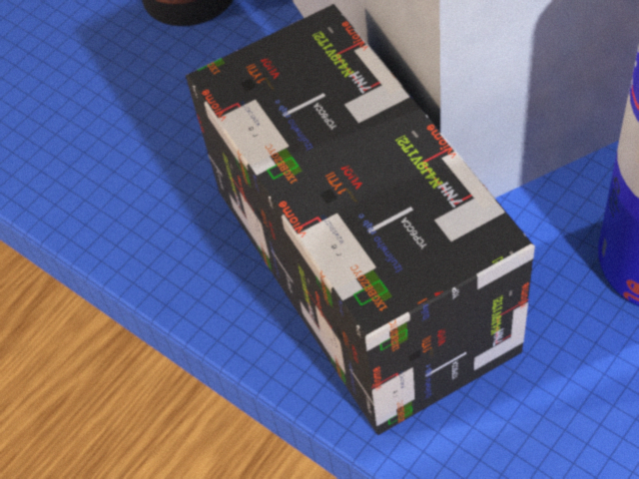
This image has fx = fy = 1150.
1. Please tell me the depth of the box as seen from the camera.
14.9 inches.
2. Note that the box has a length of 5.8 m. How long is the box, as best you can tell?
Roughly 5.8 inches. The 5.8 m figure must have the wrong number or unit.
